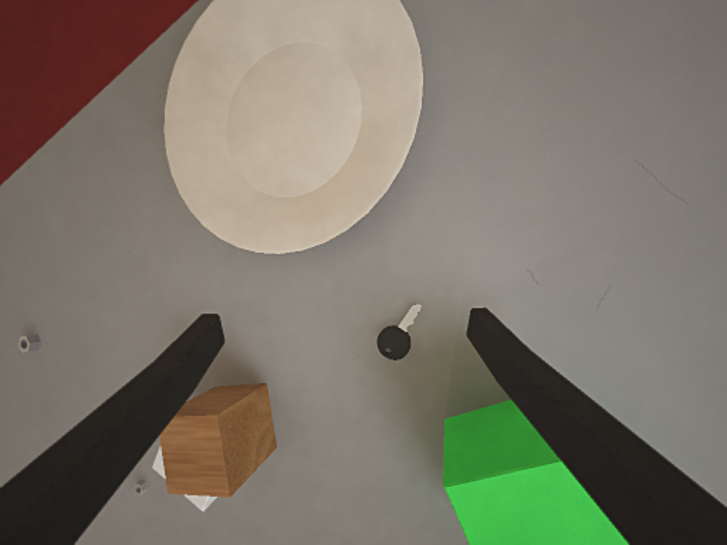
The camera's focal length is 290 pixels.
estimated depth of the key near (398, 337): 185 mm
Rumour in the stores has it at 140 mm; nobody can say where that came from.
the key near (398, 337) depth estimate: 185 mm
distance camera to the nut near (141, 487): 250 mm
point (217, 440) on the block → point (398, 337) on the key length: 125 mm
